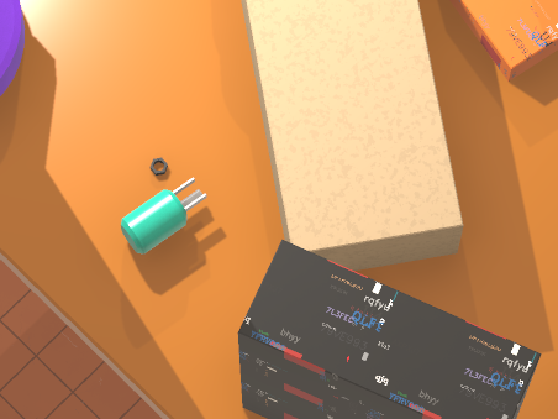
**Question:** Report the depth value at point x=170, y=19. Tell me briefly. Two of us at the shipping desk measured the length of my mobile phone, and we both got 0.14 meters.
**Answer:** Close to 1.86 meters.

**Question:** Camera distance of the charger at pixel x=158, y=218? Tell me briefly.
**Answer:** It's 1.79 meters away.

